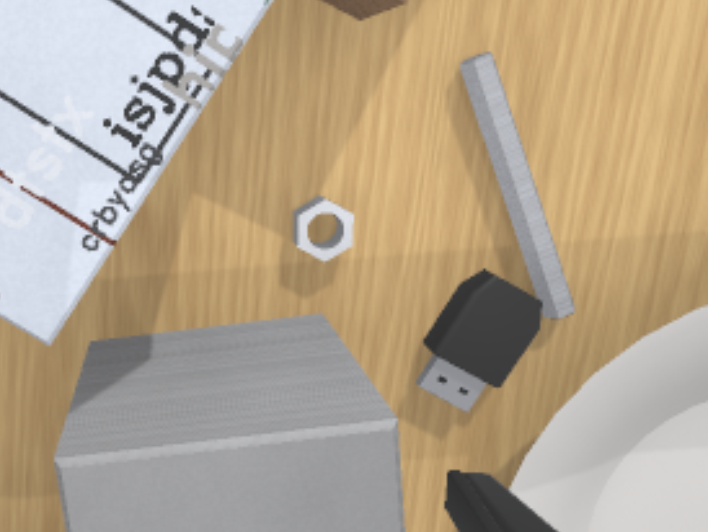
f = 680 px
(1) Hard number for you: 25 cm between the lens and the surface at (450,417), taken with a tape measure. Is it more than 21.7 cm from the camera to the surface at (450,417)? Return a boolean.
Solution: true
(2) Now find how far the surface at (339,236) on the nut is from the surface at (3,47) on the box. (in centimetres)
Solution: 12.5
